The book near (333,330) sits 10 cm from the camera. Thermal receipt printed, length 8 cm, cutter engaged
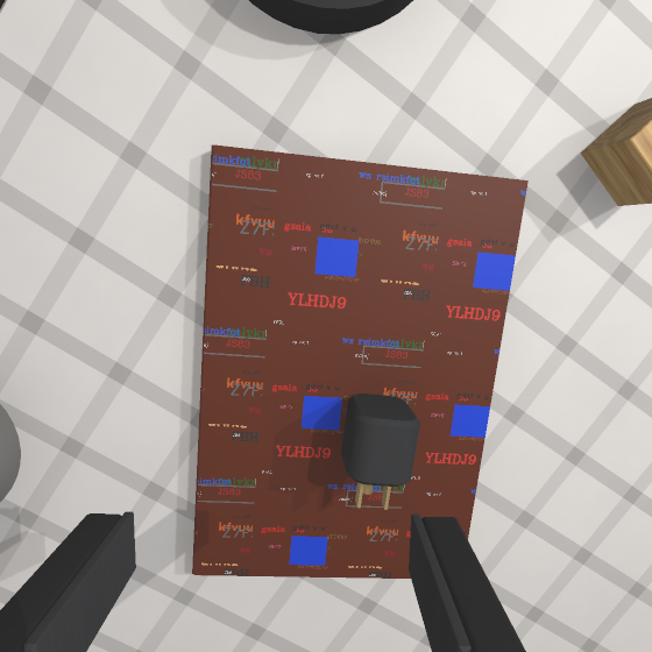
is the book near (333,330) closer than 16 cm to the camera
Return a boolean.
true
